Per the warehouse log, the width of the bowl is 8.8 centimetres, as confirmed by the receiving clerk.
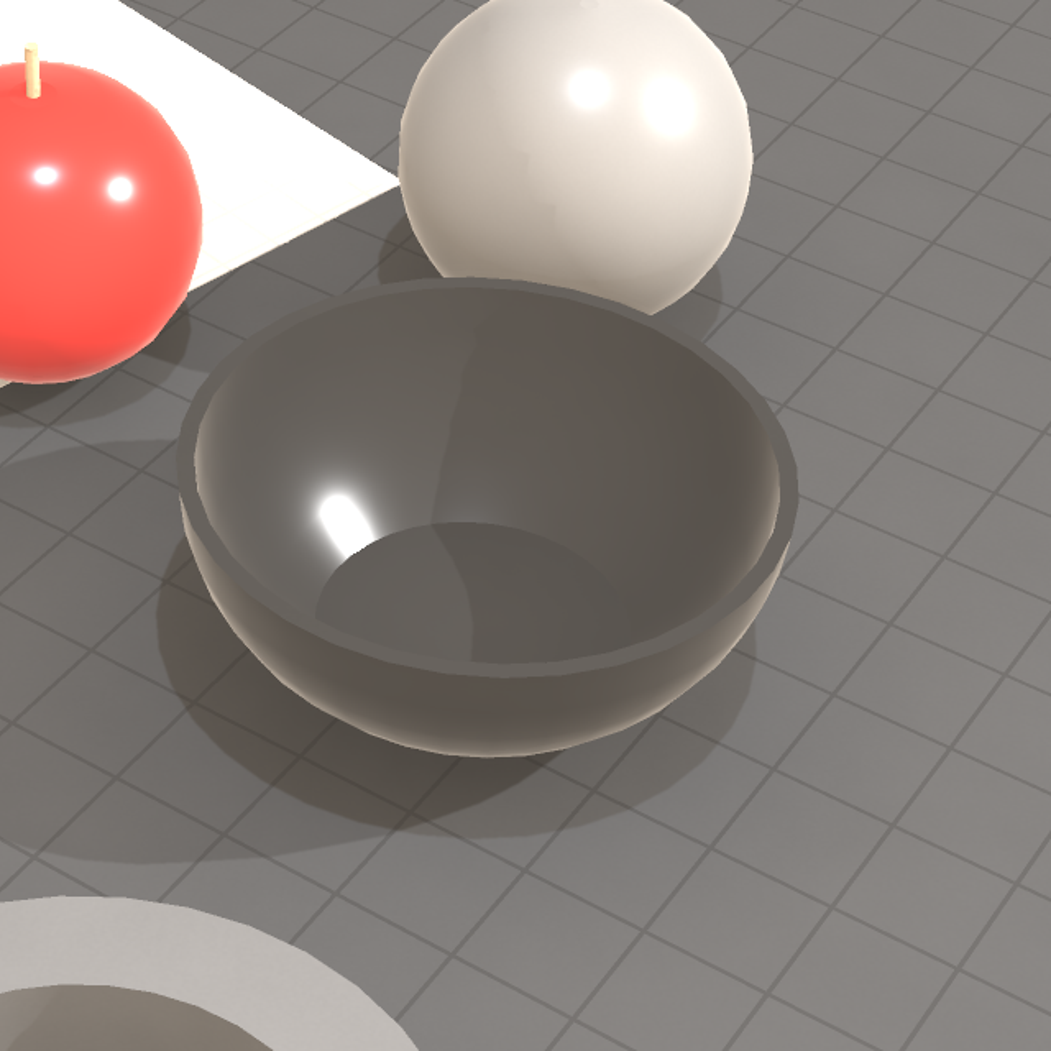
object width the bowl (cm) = 8.8
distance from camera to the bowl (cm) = 48.1
